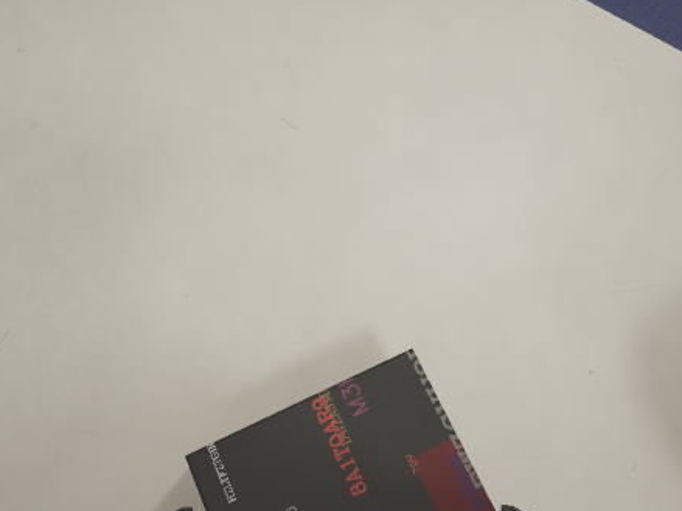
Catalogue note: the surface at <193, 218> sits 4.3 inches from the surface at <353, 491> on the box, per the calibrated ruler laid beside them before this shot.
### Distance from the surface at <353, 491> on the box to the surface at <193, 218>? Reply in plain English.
That's given as 4.3 inches.

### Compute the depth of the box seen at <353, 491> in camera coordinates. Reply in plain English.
5.9 inches from the camera.

